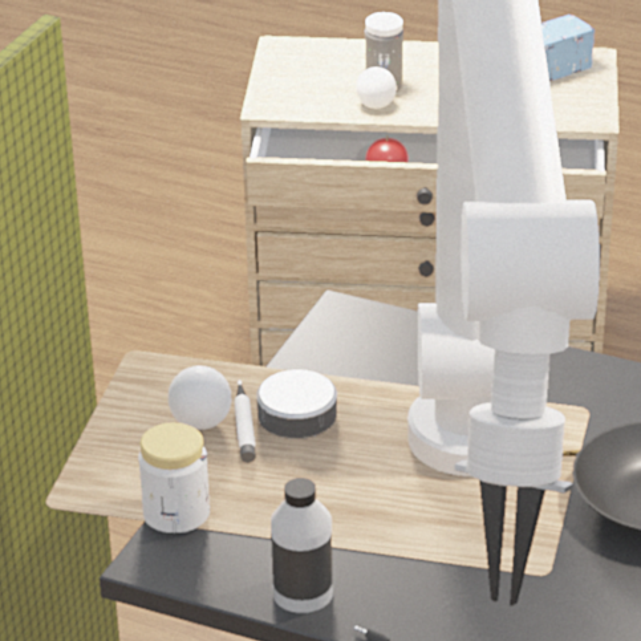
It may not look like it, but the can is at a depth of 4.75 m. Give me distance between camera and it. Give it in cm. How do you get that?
Distance from the camera ≈ 475.0 cm (your figure)
Answer: 475.0 cm
